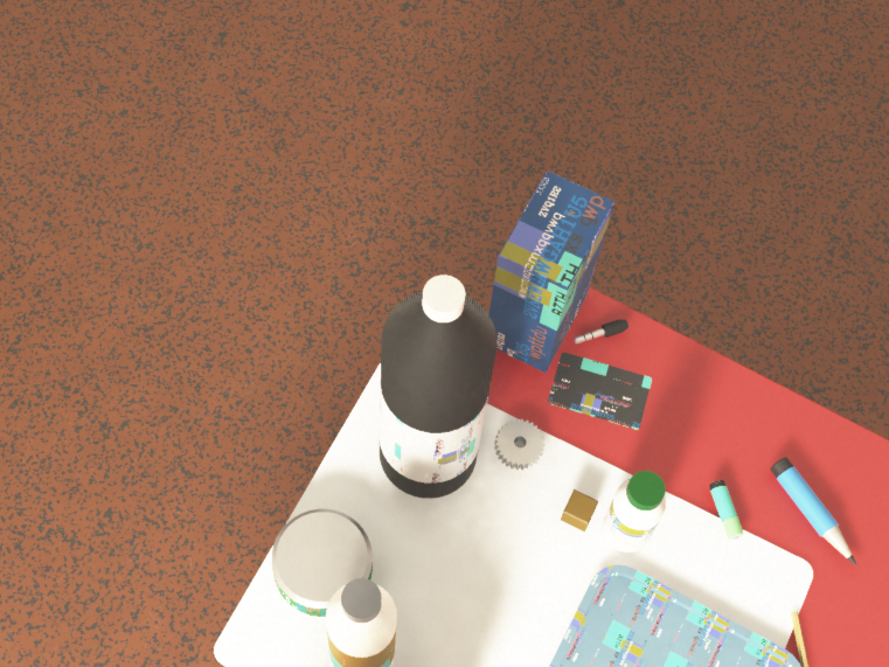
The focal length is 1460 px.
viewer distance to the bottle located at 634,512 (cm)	119.1
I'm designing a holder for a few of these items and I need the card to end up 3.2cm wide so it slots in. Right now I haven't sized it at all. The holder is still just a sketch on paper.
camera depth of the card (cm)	133.8
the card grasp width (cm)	5.2
